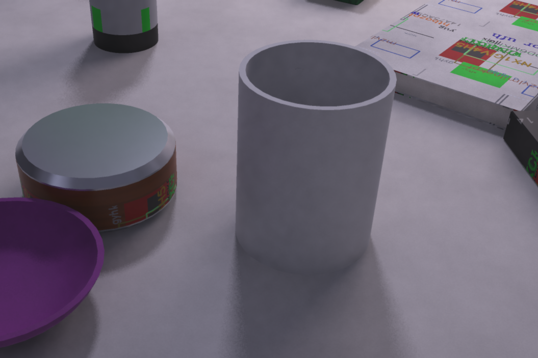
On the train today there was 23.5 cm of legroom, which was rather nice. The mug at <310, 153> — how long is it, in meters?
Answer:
My estimate is 0.115 m.
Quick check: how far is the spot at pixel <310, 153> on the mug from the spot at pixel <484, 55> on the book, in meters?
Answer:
Close to 0.277 m.
